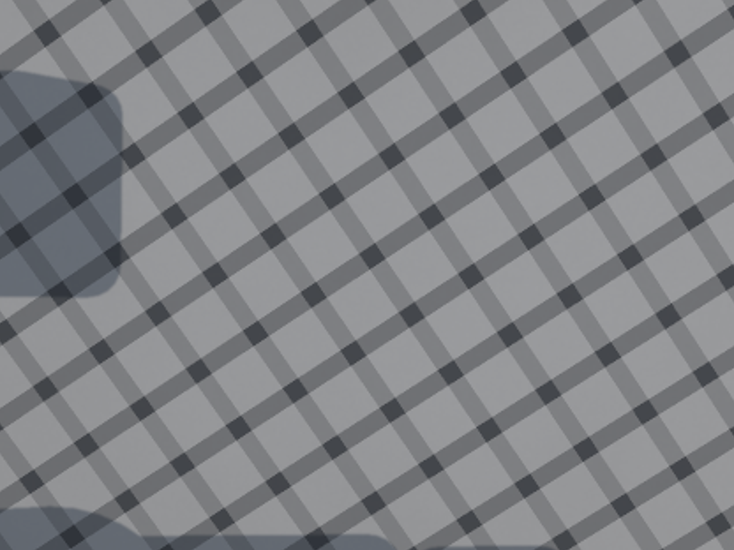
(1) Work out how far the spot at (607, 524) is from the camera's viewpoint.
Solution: Approximately 124 mm
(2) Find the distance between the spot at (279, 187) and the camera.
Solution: Approximately 122 mm
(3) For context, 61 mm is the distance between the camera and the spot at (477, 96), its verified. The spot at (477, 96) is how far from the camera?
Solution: 61 mm
